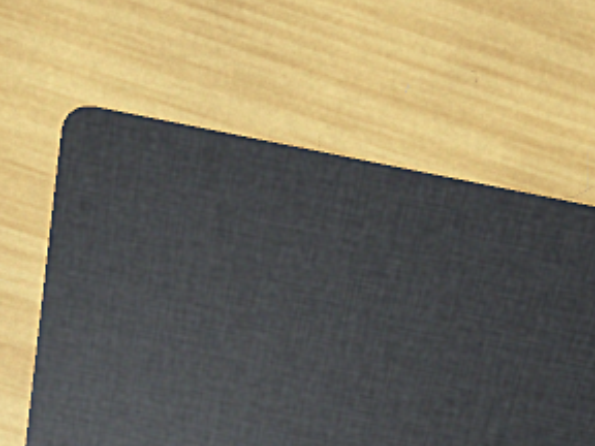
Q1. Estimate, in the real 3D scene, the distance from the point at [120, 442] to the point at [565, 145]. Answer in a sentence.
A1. The direct distance between the point at [120, 442] and the point at [565, 145] works out to 0.173 m.

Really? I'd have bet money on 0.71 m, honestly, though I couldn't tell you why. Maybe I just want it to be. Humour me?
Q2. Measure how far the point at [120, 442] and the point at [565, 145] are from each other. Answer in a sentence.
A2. The straight-line distance between the point at [120, 442] and the point at [565, 145] is 0.173 m.

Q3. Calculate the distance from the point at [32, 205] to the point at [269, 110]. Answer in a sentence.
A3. The point at [32, 205] and the point at [269, 110] are 0.081 m apart.

